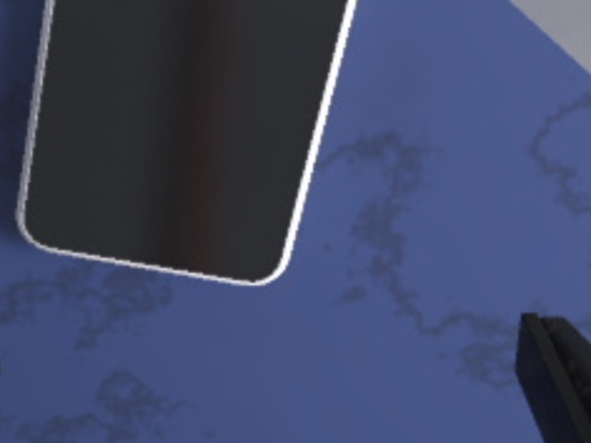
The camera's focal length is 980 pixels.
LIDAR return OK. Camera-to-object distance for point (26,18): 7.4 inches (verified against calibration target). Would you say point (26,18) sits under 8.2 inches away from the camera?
Yes.
